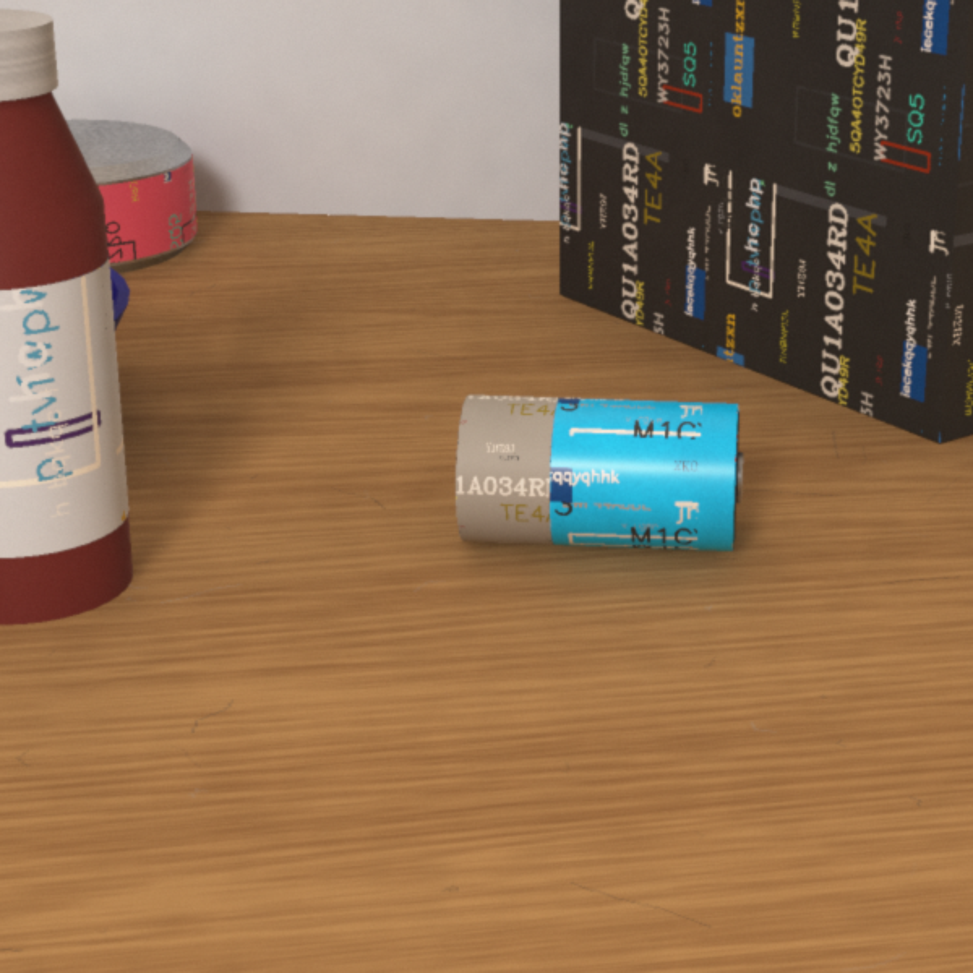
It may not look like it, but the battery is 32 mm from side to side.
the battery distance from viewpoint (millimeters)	460
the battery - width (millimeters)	32
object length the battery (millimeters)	61
